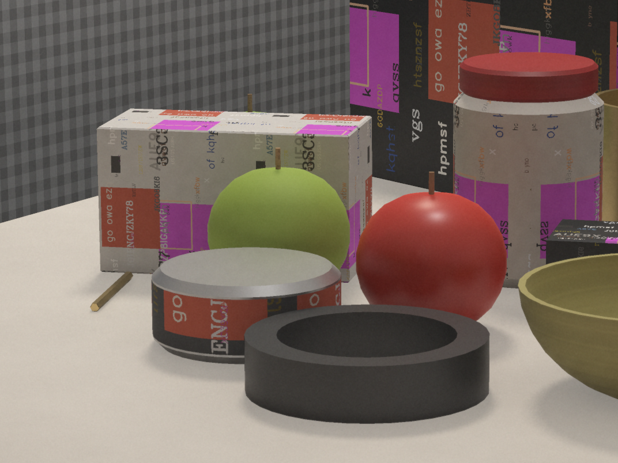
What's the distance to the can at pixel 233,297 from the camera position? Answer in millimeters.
1148 mm
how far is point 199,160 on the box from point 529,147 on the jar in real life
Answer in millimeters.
164 mm
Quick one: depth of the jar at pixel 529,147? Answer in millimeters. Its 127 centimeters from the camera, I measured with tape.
1270 mm
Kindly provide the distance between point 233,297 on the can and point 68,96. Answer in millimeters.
660 mm
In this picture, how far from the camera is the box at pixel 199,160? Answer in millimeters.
1309 mm
